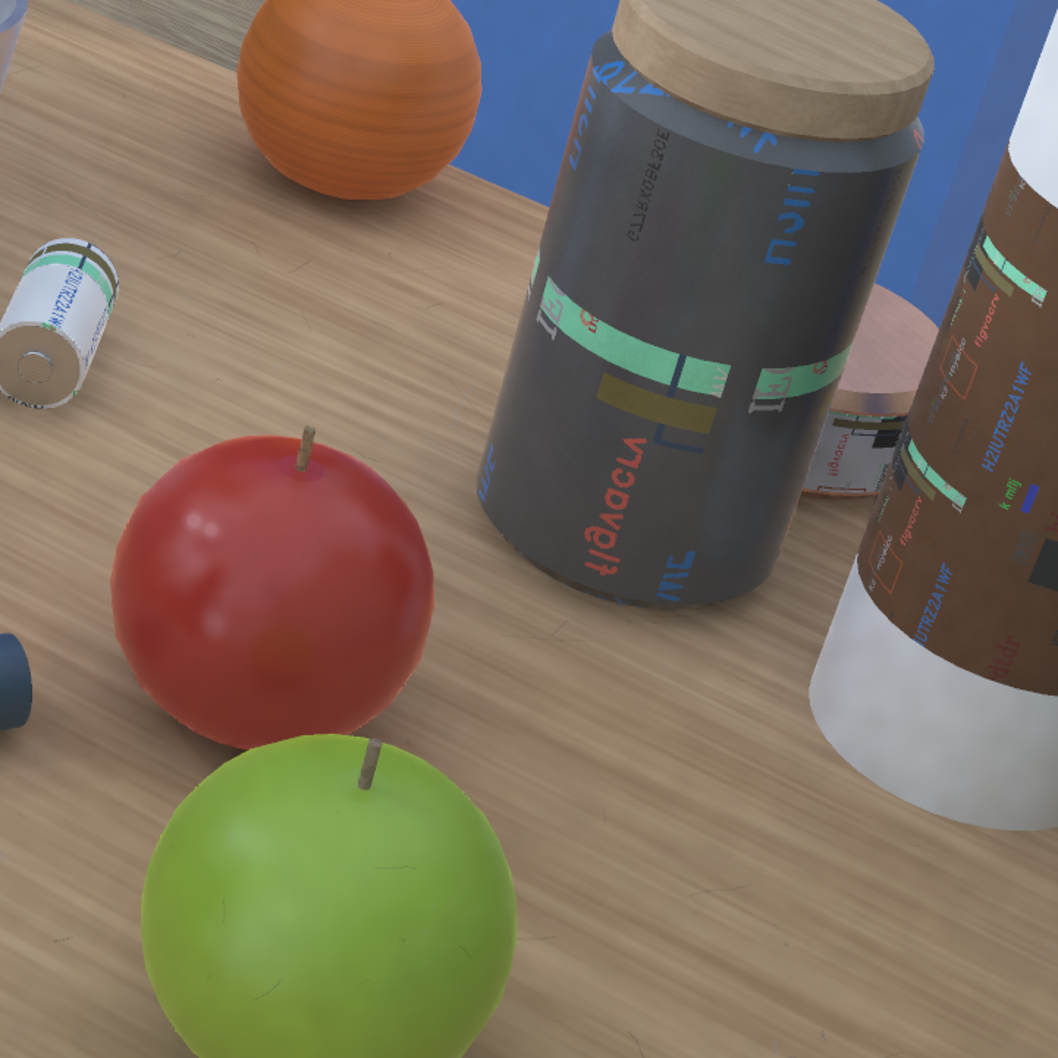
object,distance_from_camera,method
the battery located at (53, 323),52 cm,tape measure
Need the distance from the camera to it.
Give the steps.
Depth ≈ 52.0 cm (from the question)
Answer: 52.0 cm
